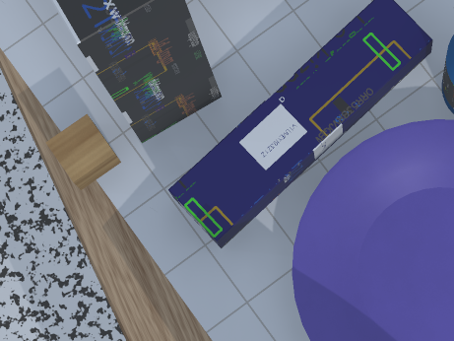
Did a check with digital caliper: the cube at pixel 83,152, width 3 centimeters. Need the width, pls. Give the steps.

True size ≈ 3.0 cm (given)
There's nothing to calculate: the width is 3.0 cm.
